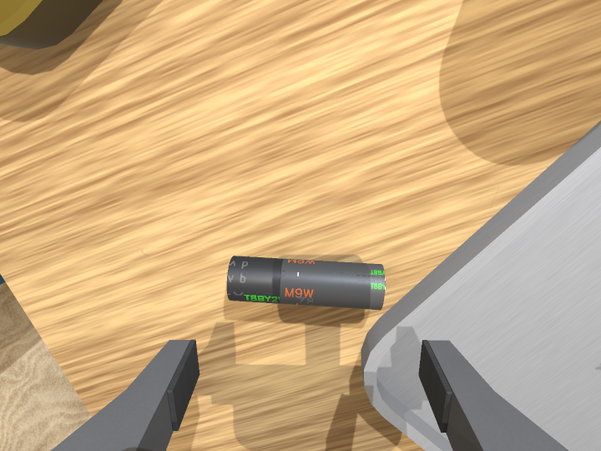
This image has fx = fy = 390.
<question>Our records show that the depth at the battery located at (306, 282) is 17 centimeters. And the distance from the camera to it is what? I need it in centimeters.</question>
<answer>17</answer>
